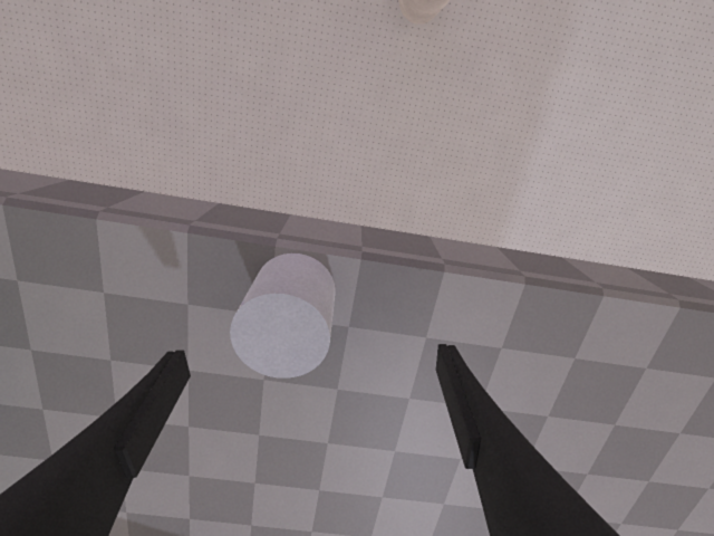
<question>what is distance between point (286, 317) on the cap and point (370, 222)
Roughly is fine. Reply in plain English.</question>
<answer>About 90 cm apart.</answer>
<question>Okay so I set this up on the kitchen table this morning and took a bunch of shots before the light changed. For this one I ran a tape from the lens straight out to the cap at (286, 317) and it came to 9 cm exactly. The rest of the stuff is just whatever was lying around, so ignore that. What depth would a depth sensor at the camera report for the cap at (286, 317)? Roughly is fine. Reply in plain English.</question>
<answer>The camera is 9 cm from the cap at (286, 317).</answer>
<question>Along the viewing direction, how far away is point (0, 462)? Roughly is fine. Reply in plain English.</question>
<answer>14 cm.</answer>
